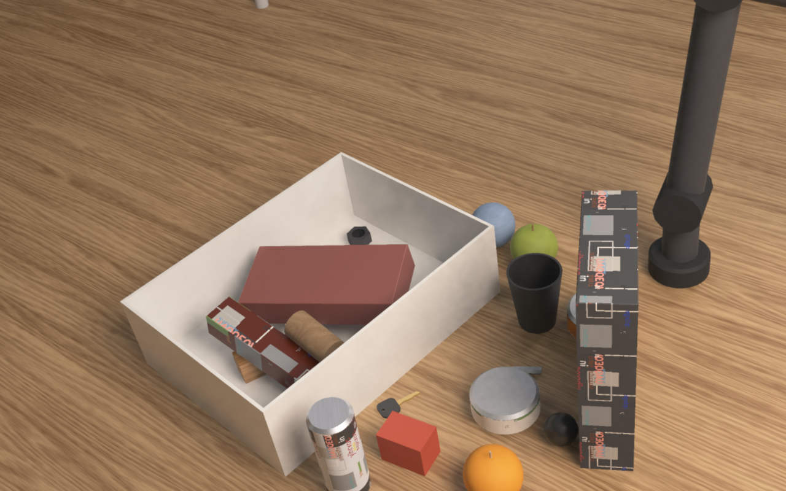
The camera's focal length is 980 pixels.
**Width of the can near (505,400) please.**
Something like 8.3 centimeters.

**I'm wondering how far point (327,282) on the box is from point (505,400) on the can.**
Just about 29.1 centimeters.

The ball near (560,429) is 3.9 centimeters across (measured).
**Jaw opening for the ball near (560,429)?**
It's 3.9 centimeters.

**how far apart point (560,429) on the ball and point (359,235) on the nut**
It comes to 50 centimeters.

